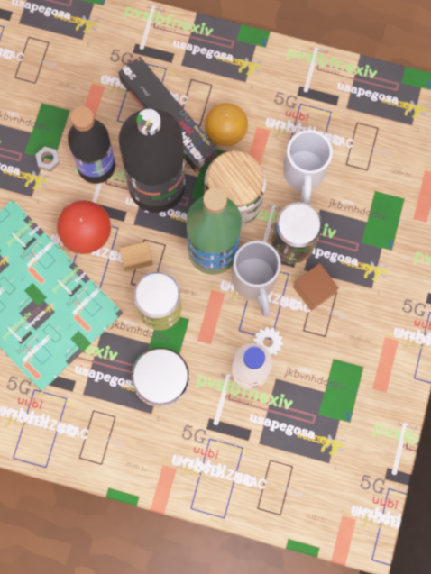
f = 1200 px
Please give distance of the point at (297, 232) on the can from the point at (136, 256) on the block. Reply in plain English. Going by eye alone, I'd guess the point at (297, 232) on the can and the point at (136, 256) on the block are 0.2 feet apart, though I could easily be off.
From the point at (297, 232) on the can to the point at (136, 256) on the block it is 0.8 feet.

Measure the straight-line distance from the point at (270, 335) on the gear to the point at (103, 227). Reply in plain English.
The vector from the point at (270, 335) on the gear to the point at (103, 227) has a length of 1 foot.

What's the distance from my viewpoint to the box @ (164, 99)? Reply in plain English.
The camera depth at the box @ (164, 99) is 6 feet.

